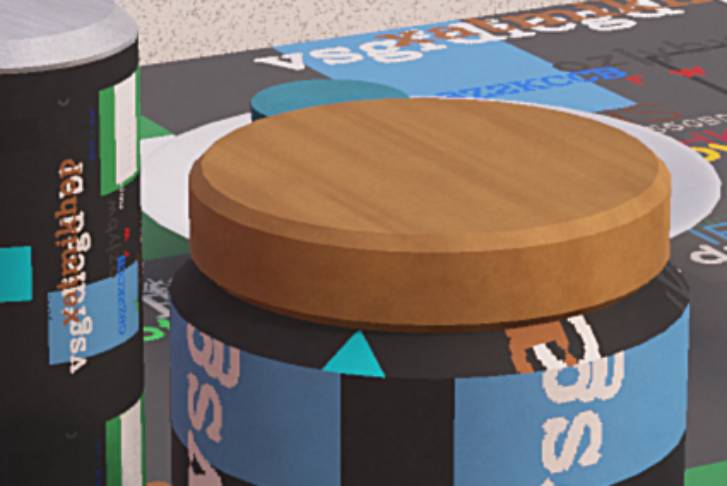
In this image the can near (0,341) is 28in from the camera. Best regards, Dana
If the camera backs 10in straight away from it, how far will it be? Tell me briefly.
Going by the figure you gave, it's 38in.

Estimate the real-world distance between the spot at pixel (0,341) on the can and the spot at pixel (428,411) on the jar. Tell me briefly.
6.3in

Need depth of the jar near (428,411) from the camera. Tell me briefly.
That's 22.5in.

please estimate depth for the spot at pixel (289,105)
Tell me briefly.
The depth is 29in.

